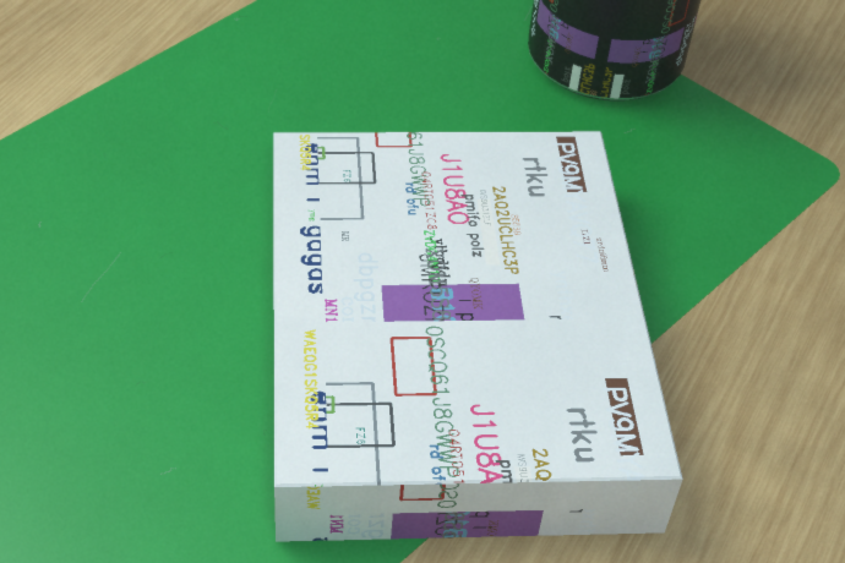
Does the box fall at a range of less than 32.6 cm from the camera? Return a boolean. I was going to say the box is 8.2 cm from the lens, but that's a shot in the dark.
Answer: False
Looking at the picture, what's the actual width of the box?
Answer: 13.3 cm
